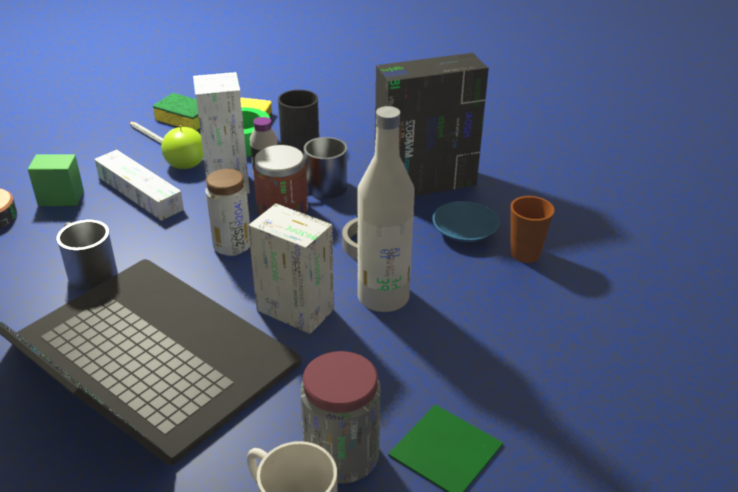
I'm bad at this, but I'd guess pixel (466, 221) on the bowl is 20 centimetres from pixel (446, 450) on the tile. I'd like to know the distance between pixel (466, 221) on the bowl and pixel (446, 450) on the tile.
Roughly 47.8 centimetres in a straight line.
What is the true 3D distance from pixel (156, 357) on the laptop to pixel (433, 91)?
Somewhere around 59.7 centimetres.
